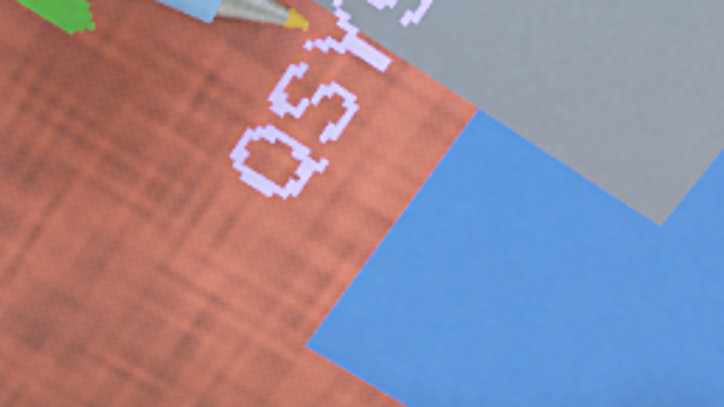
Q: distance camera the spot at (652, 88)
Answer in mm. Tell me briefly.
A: Roughly 149 millimetres.
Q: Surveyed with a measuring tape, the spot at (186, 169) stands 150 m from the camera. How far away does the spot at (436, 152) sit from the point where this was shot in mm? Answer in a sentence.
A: It's about 151 millimetres away.
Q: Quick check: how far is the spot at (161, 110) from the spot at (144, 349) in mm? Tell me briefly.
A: 28 millimetres or so.
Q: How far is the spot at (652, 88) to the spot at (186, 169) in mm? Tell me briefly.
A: Looks like 49 millimetres.
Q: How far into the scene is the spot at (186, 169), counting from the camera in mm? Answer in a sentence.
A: Roughly 151 millimetres. The 150 m figure must have the wrong number or unit.
